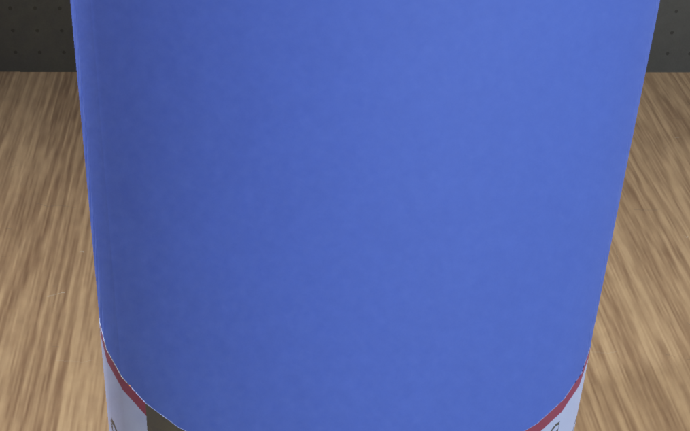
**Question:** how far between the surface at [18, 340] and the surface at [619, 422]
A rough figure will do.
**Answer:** 9 inches

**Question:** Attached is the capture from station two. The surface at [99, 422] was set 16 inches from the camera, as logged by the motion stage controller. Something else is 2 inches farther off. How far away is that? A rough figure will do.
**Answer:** 18 inches

